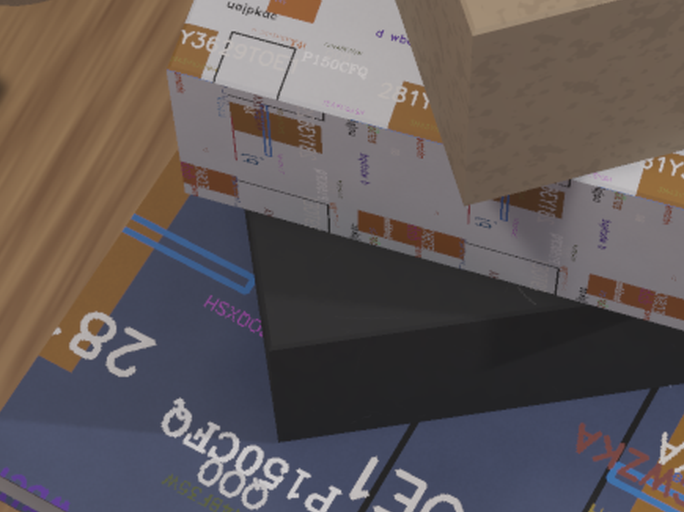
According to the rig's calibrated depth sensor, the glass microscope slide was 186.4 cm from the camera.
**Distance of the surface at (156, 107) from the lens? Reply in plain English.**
The distance from the camera to the surface at (156, 107) is 71.6 cm.

